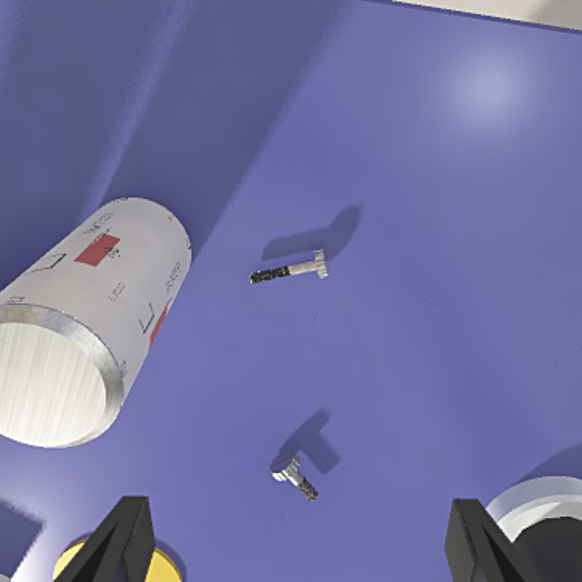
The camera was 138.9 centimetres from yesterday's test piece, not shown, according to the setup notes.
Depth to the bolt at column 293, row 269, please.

28.9 centimetres.

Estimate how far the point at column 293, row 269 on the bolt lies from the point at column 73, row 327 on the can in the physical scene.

14 centimetres.

